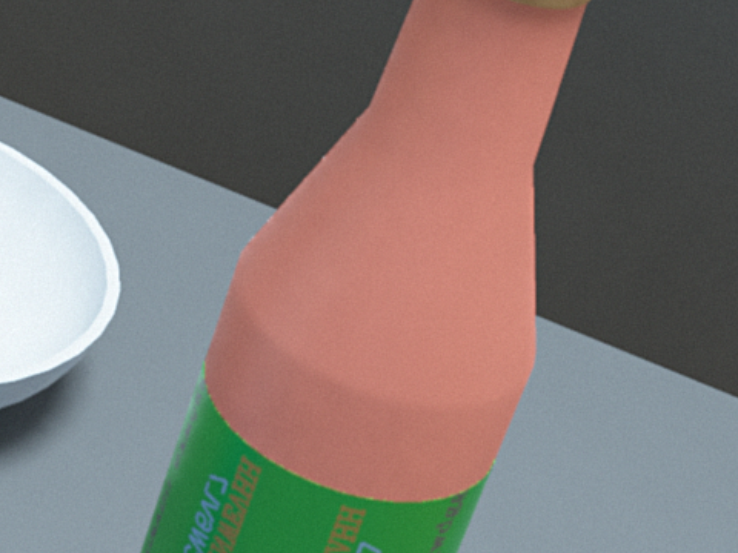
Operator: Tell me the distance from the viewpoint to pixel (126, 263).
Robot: 797 mm.
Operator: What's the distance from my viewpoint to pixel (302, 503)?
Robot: 539 mm.
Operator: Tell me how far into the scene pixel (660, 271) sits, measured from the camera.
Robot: 1009 mm.
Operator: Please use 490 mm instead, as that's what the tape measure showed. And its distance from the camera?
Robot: 490 mm.
